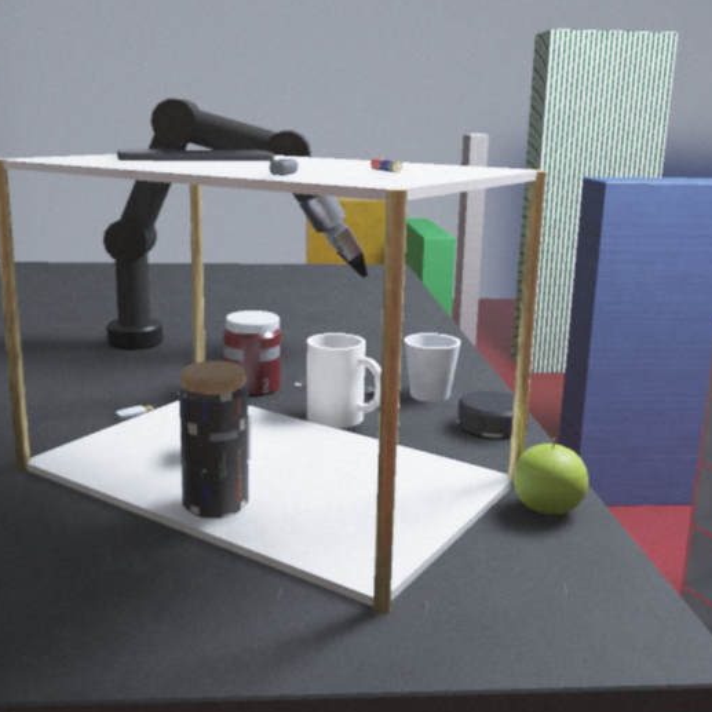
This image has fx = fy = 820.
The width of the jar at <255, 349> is 73 millimetres.
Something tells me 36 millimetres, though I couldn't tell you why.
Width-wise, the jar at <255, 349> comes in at 73 millimetres.
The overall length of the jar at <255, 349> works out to 112 millimetres.
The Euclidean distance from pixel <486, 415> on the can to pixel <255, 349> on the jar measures 315 millimetres.
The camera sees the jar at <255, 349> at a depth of 1079 millimetres.
